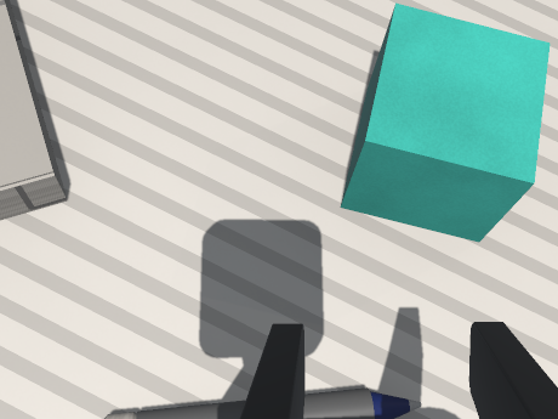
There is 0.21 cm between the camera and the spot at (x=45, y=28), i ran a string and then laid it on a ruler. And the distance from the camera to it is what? It looks closer to 27 cm, so I'd double-check that 0.21 cm.
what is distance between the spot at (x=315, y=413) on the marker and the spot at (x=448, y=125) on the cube approx. 9.1 cm
